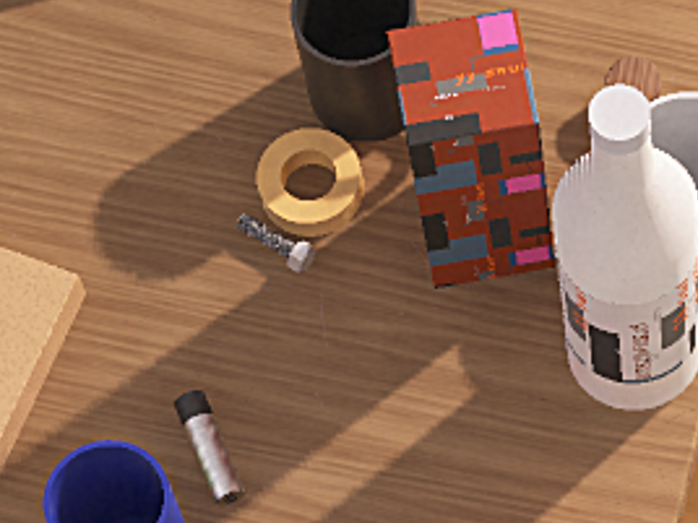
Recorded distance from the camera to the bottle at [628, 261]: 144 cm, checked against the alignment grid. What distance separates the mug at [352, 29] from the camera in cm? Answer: 163 cm
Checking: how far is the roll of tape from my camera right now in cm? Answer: 161 cm
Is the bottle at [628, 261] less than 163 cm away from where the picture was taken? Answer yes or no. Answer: Yes
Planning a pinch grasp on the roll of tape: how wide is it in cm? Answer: 4 cm
